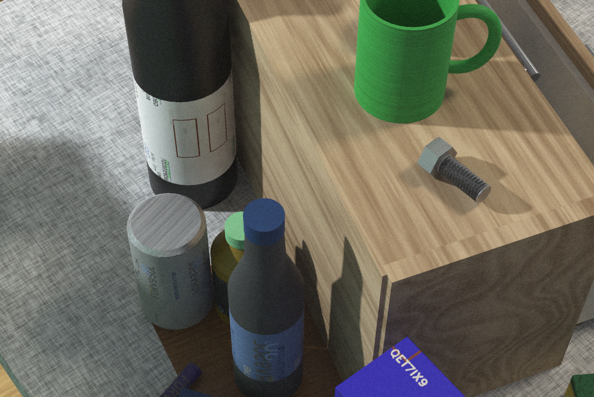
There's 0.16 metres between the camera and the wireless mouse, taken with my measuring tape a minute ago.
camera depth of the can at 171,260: 0.92 metres
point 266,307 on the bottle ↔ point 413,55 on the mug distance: 0.22 metres
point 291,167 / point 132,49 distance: 0.17 metres
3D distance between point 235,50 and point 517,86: 0.26 metres
